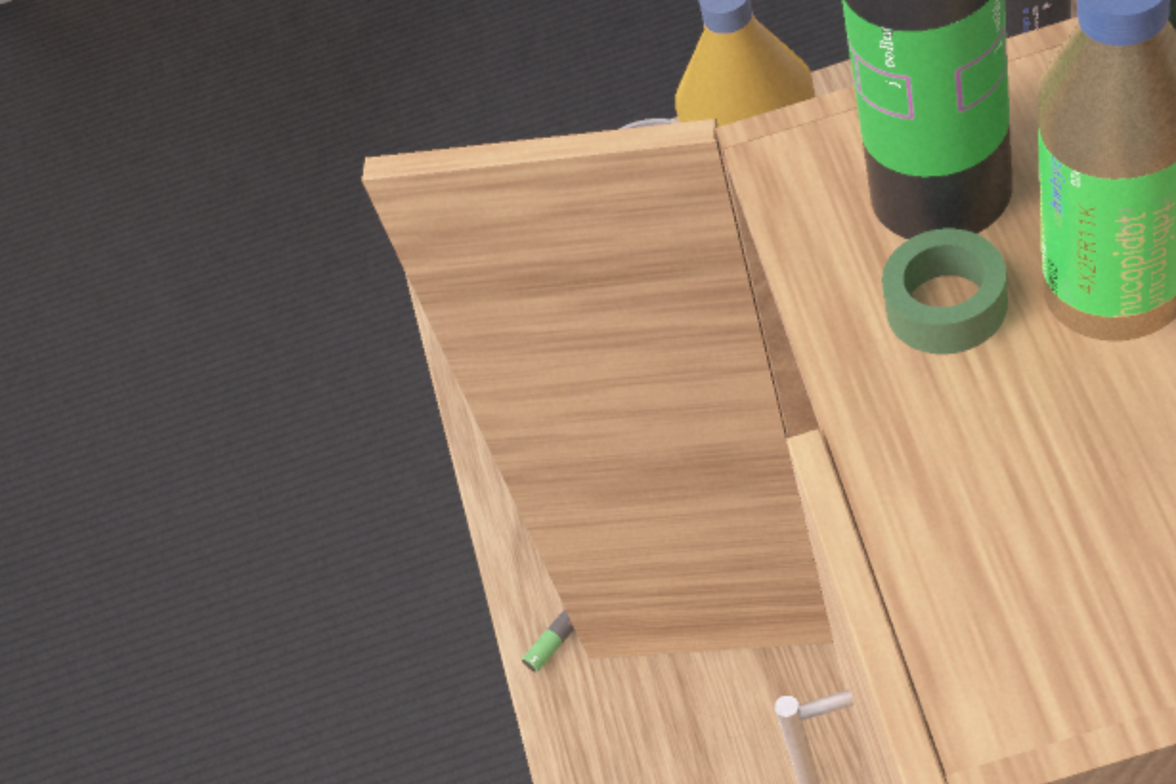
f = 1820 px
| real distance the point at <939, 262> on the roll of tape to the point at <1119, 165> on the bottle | 11.8 centimetres. |
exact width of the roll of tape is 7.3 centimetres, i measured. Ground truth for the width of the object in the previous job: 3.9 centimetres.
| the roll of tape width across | 7.3 centimetres. |
